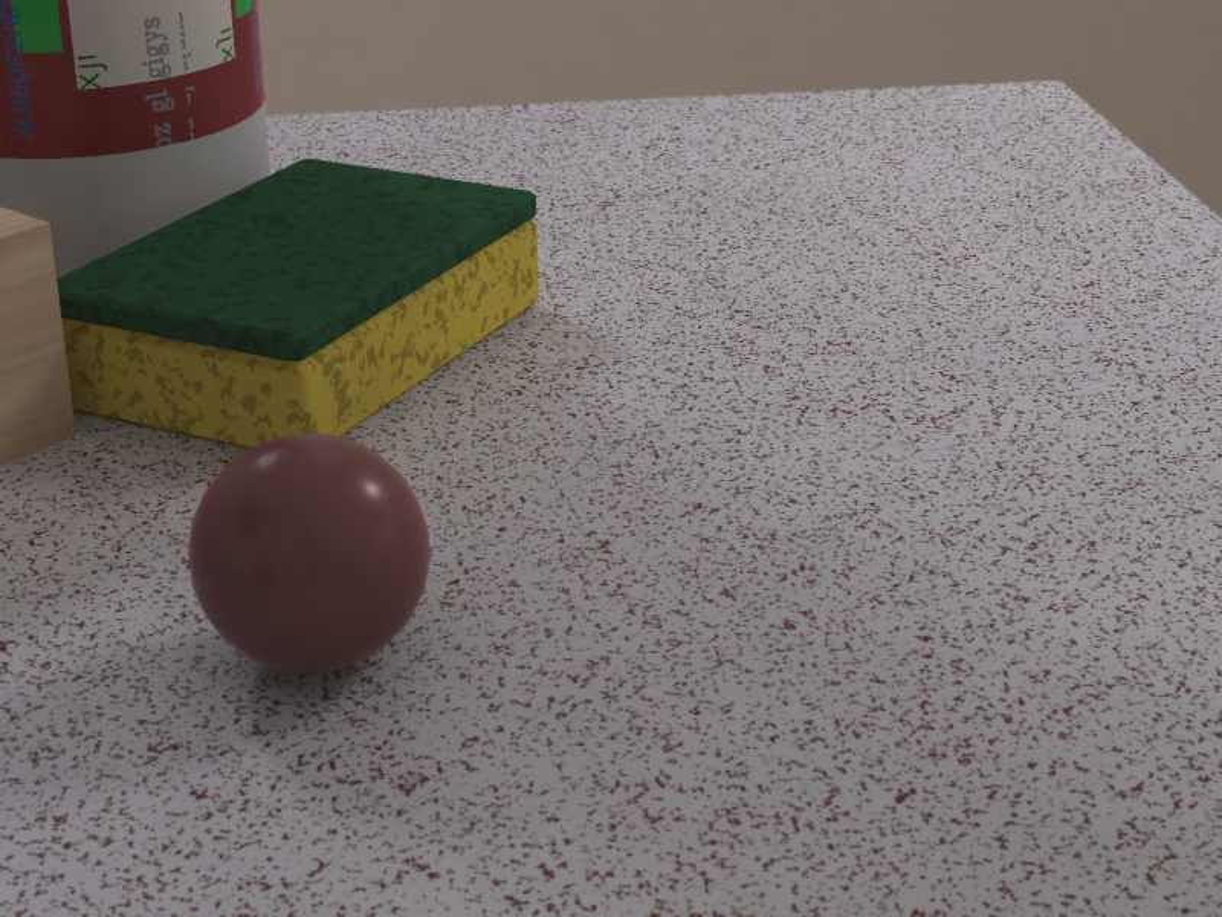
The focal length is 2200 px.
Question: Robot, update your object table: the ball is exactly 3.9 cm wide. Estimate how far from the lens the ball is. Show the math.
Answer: Physical size = 3.9 cm (given)
Edges: (223, 638), (393, 468)
Size in pixels = sqrt((393 - 223)**2 + (638 - 468)**2) = 240 px
Distance = focal length * physical size / size in pixels = 2200 * 3.9 / 240 = 35.8 cm
